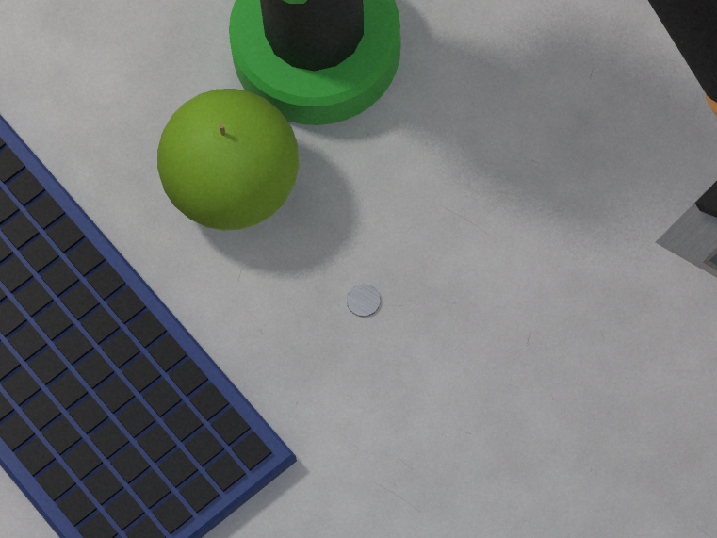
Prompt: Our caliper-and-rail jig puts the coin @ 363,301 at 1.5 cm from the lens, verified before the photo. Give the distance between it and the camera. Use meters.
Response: It looks closer to 1.52m, so I'd double-check that 1.5 cm.

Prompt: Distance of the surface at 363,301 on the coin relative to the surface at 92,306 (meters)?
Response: I get 0.16m.

